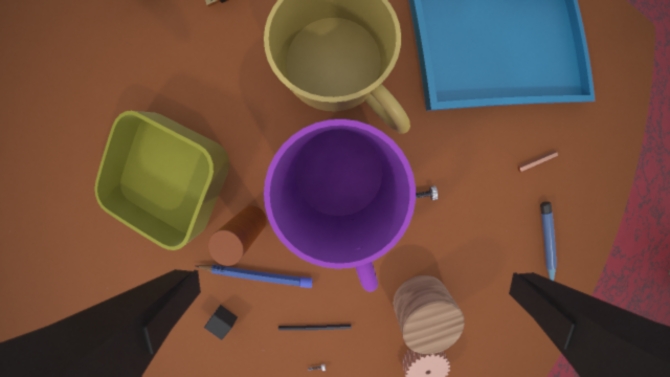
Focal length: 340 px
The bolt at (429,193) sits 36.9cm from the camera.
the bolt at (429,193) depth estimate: 36.9cm.
